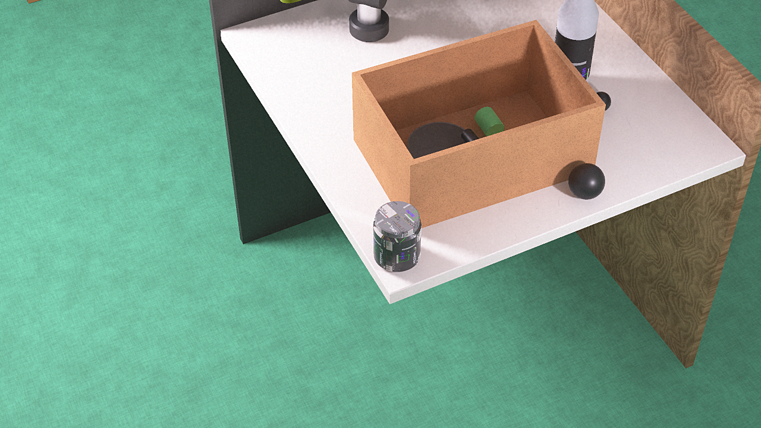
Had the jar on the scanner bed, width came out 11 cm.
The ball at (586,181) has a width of 9 cm.
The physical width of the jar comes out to 11 cm.
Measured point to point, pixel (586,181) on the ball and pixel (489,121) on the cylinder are 33 cm apart.
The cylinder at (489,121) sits 327 cm from the camera.
